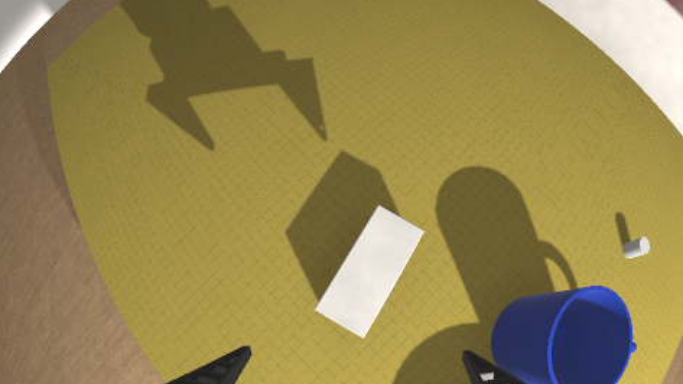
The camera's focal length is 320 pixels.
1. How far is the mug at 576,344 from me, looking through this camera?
Around 0.203 metres
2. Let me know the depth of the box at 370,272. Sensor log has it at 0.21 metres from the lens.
0.21 metres
